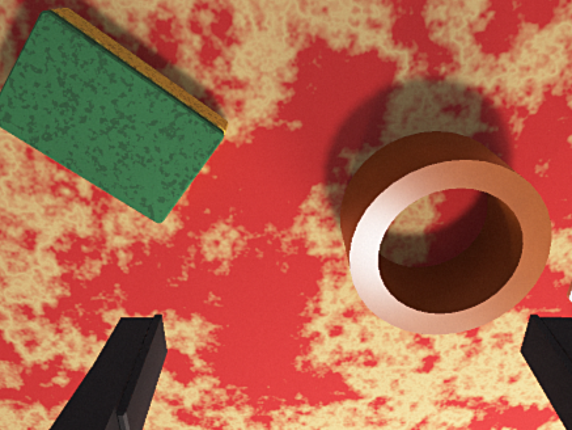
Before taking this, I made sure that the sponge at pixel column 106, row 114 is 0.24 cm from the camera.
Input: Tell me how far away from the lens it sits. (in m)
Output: That 0.24 cm doesn't fit this picture. I'd estimate 0.24 m.
